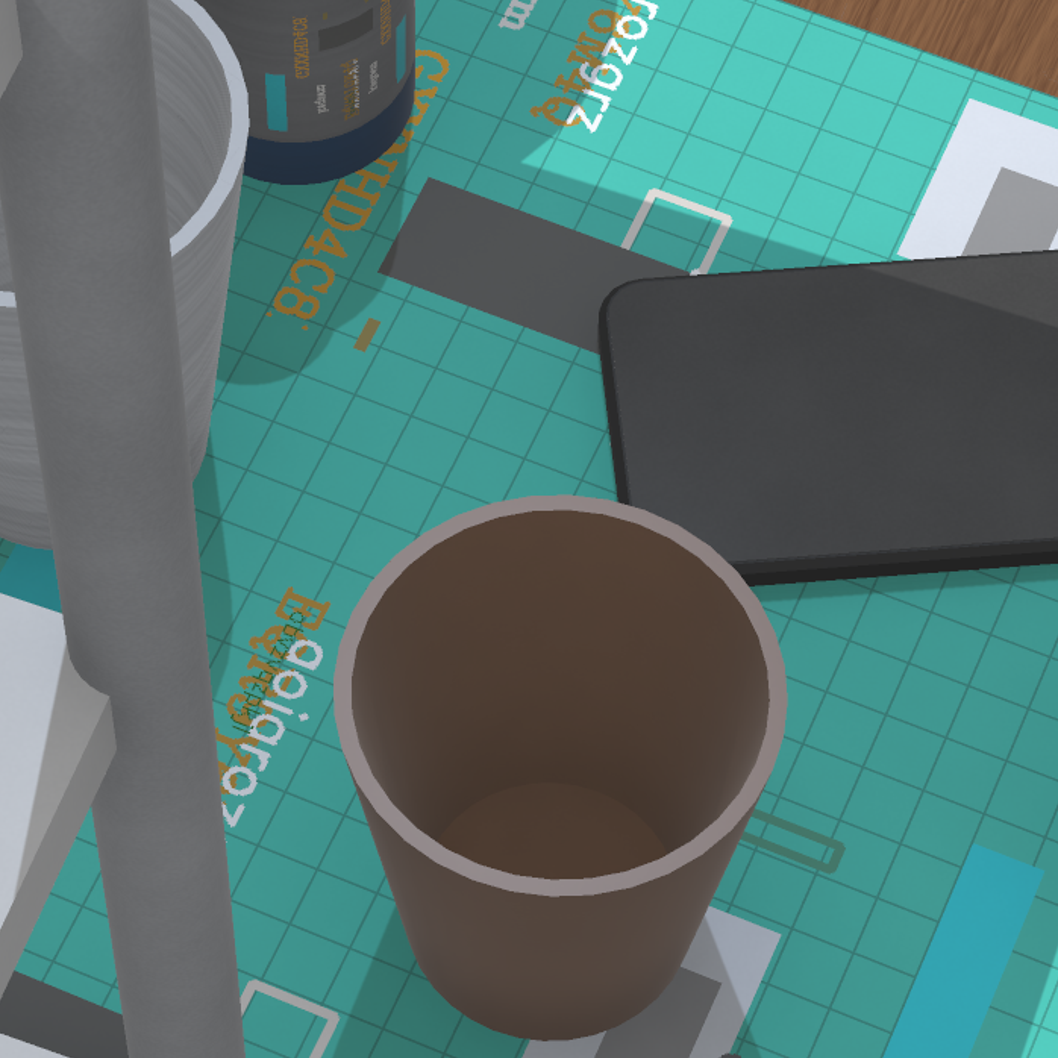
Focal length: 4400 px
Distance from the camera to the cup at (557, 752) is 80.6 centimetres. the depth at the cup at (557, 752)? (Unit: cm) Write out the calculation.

Depth = 80.6 cm (given)
Answer: 80.6 cm
